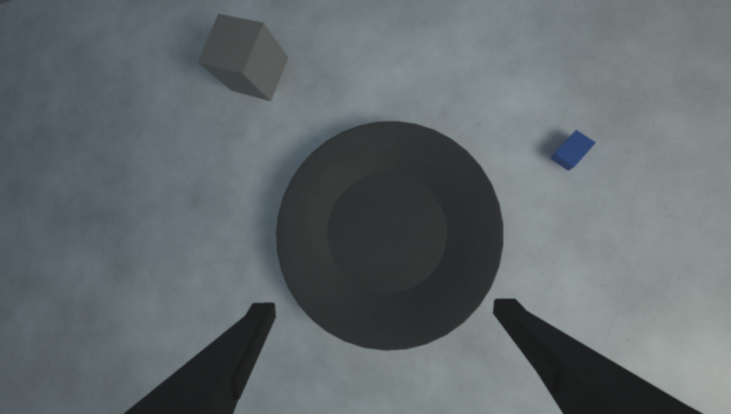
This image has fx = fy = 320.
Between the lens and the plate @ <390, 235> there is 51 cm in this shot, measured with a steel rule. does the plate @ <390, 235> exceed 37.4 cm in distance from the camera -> yes
